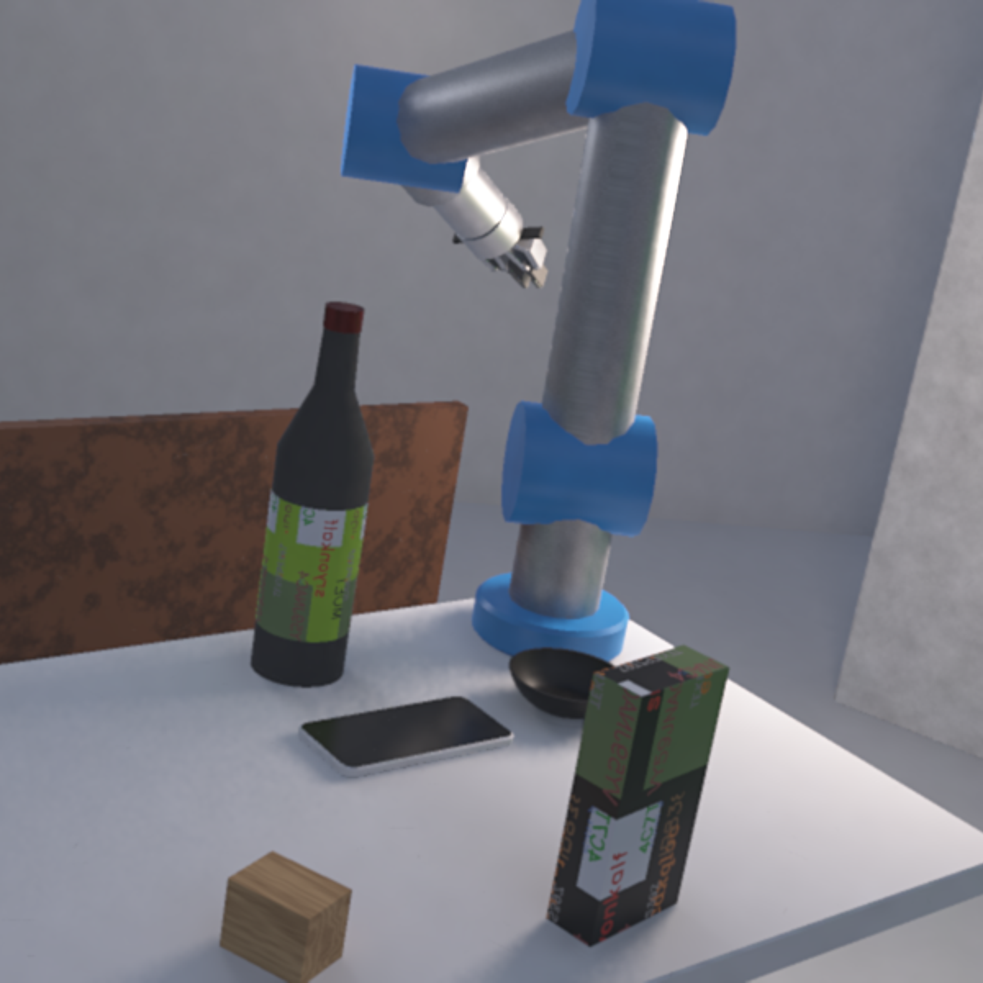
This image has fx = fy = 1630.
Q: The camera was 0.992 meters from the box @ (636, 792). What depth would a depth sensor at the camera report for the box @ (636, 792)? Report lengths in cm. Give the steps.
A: Depth ≈ 99.2 cm (as stated)
So the depth is 99.2 cm.
